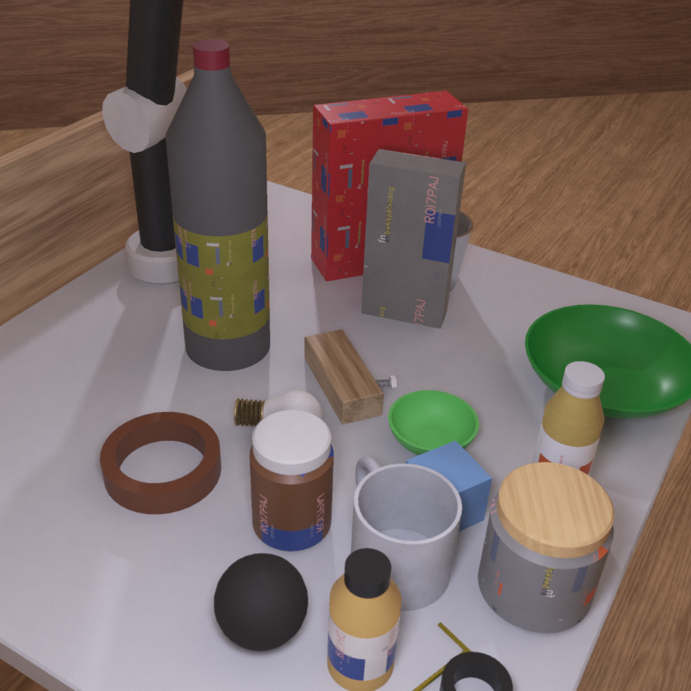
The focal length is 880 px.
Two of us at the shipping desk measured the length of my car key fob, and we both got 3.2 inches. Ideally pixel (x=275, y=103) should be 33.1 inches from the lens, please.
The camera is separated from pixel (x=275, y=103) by 123.6 inches.
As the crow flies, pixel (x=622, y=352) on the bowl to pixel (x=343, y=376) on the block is 11.9 inches.
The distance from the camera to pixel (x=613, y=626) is 58.3 inches.
